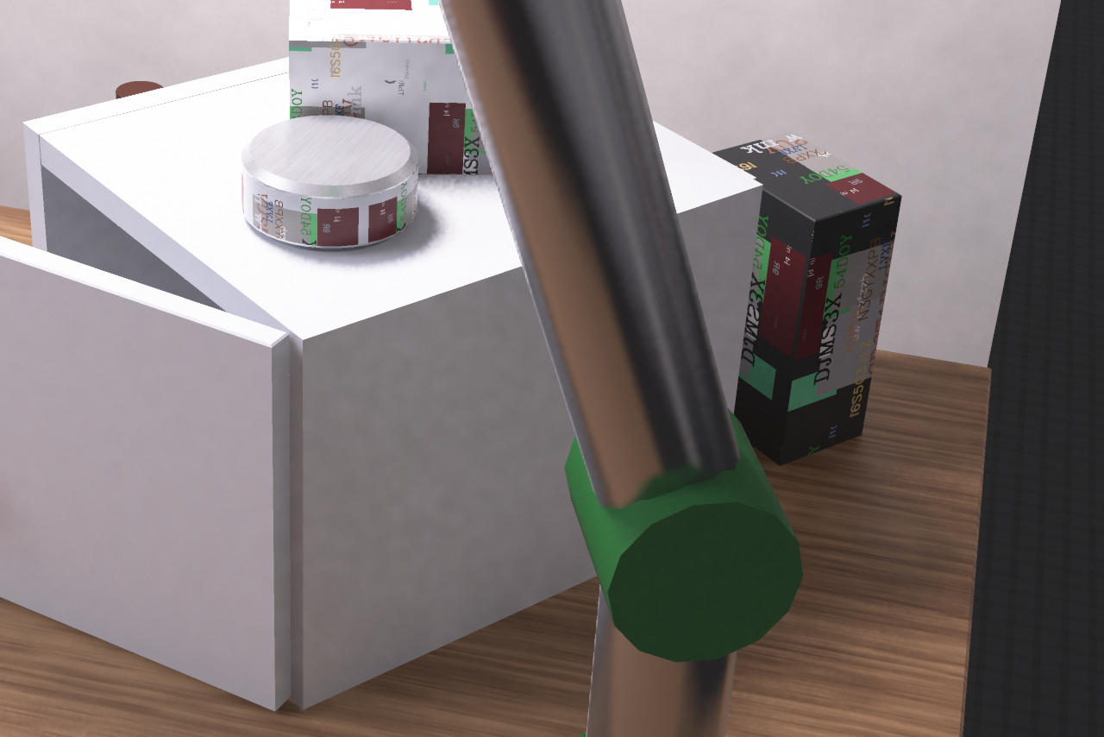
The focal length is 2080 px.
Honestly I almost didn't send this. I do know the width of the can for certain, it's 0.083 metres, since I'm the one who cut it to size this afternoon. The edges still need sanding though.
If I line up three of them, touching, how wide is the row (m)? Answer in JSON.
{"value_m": 0.249}

